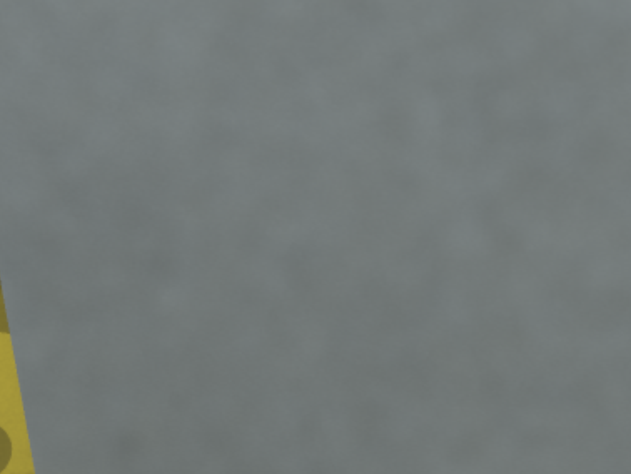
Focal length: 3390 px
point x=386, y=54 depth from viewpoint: 465 mm.
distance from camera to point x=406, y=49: 464 mm.
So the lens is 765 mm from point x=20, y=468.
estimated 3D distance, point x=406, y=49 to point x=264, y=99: 26 mm.
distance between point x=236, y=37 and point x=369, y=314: 74 mm.
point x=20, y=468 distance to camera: 765 mm.
